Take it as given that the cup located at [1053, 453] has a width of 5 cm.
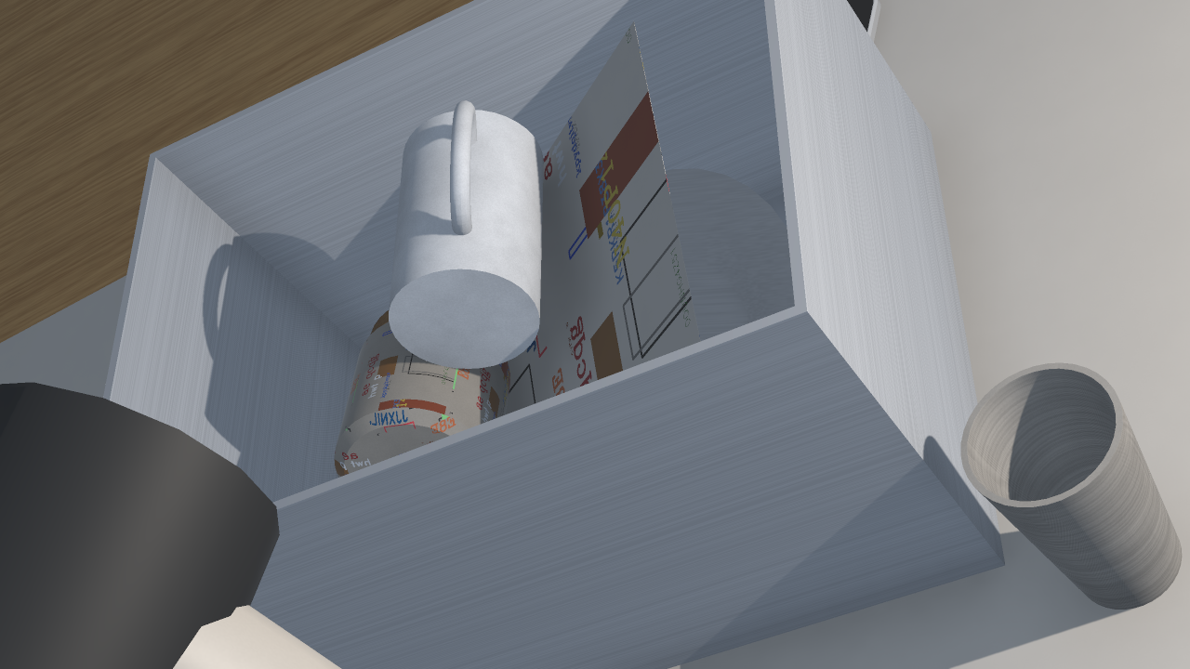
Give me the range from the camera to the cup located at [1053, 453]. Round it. 68 cm
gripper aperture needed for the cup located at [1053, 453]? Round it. 5 cm
